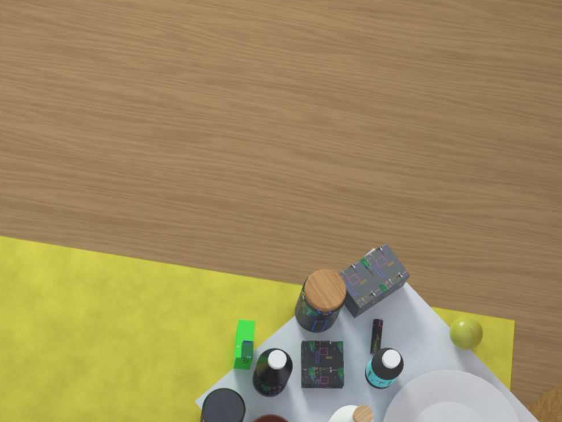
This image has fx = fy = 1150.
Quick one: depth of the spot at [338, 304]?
Approx. 2 m

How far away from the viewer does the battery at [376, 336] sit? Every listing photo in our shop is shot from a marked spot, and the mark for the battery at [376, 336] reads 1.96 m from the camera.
1.96 m

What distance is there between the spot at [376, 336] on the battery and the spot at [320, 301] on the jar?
Approx. 0.17 m

